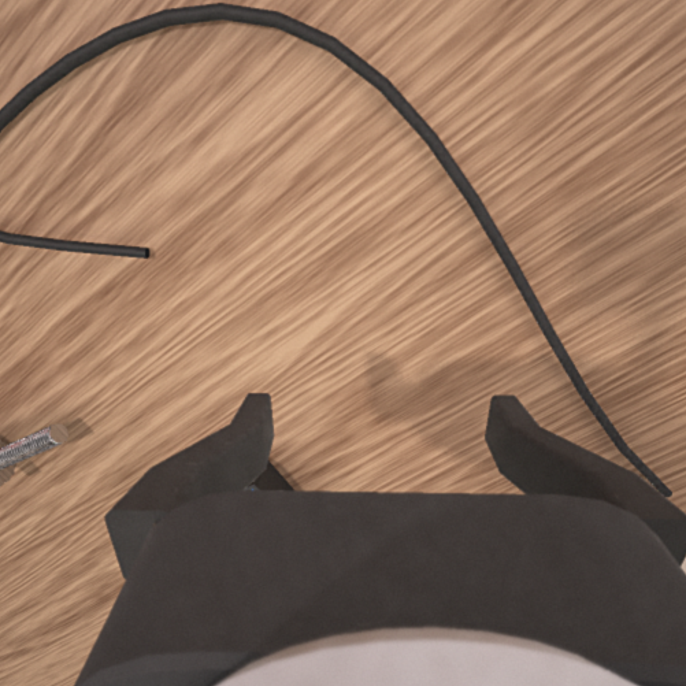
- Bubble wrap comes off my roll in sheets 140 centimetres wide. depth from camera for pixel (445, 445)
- 25.1 centimetres
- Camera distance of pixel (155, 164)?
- 18.5 centimetres
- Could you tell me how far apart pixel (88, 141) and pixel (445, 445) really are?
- 23.1 centimetres
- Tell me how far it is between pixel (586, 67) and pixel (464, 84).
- 4.6 centimetres
